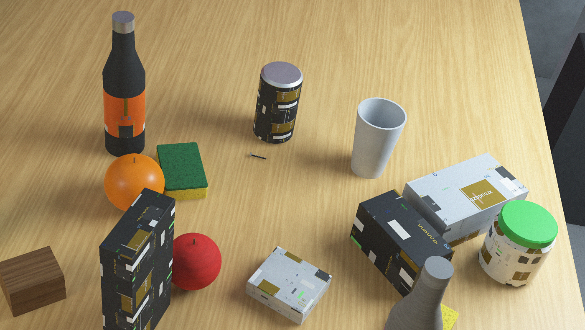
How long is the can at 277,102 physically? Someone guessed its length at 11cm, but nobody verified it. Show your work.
Depth: about 118.5 cm
Edge pixels: (270, 143), (284, 61)
Span in the image = sqrt((284 - 270)^2 + (143 - 61)^2) = 83 px
Focal length: about 750 px
Real span = depth * span in the image / focal length = 118.5 * 83 / 750 = 13.1 cm
